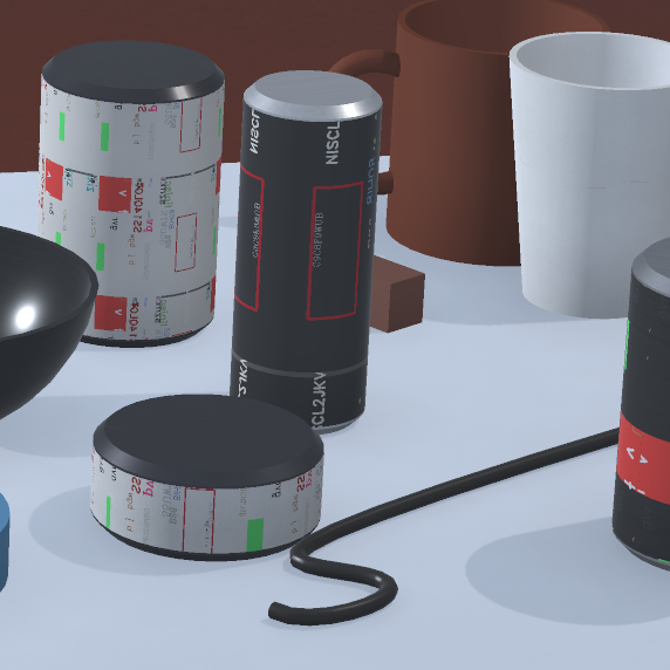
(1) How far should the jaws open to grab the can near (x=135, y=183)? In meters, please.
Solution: 0.07 meters
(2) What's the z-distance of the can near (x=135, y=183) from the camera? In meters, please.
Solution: 1.86 meters
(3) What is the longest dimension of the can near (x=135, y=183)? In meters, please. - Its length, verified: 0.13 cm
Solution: It looks closer to 0.13 meters, so I'd double-check that 0.13 cm.
